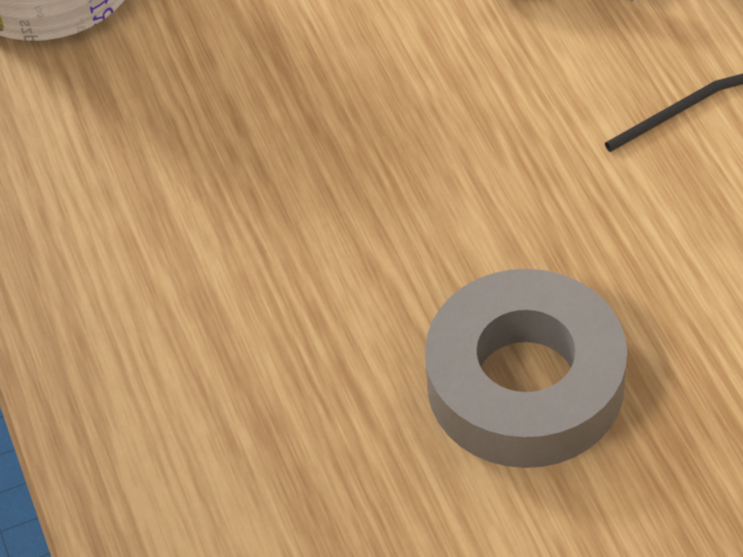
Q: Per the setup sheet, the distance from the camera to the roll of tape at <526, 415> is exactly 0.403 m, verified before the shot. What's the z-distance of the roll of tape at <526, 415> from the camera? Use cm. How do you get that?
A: Depth = 40.3 cm (given)
Answer: 40.3 cm
